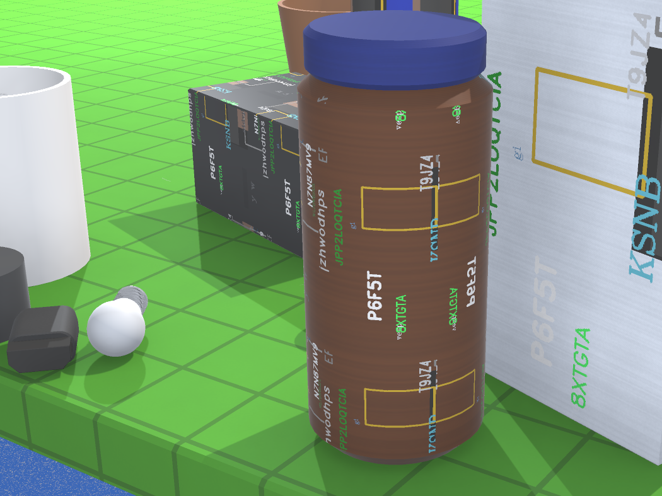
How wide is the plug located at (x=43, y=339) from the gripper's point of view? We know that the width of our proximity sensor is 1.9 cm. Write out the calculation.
Distance ~ 44.3 cm
Endpoints: (8, 341), (78, 336)
Span in pixels = sqrt((78 - 8)**2 + (341 - 336)**2) = 70 px
Focal length ~ 1110 px
Actual span = distance * span in pixels / focal length = 44.3 * 70 / 1110 = 2.8 cm
